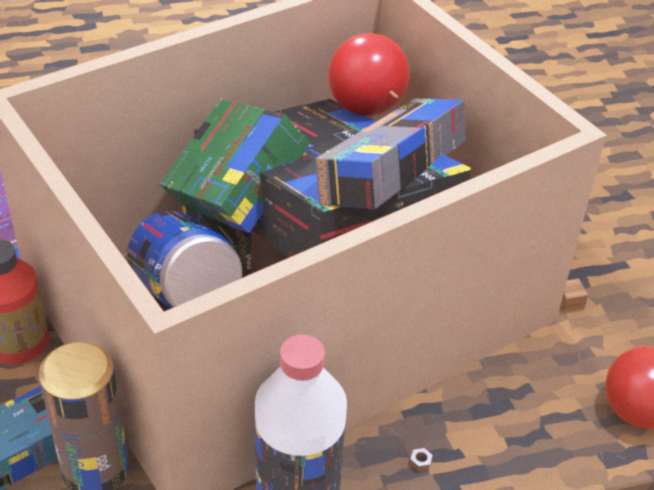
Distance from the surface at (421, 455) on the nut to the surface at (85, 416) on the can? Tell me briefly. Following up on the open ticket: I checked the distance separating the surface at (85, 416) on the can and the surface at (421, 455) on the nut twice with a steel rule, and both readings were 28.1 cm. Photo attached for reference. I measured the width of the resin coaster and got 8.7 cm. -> I get 28.1 cm.
